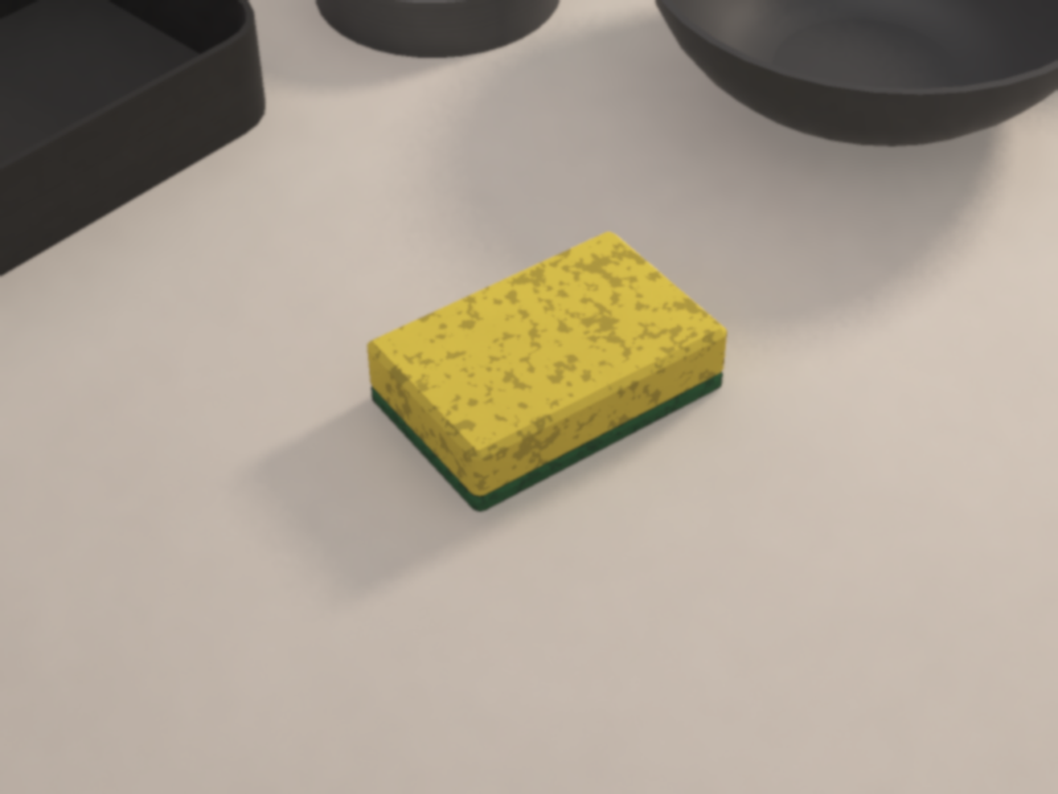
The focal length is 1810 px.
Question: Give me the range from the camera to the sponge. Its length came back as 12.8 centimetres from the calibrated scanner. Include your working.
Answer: Physical span = 12.8 cm (from the question)
Edge pixels: (406, 437), (683, 292)
Span in pixels = √((683 − 406)² + (437 − 292)²) = 313 px
Distance = focal length × physical span / span in pixels = 1810 × 12.8 / 313 = 74.0 cm
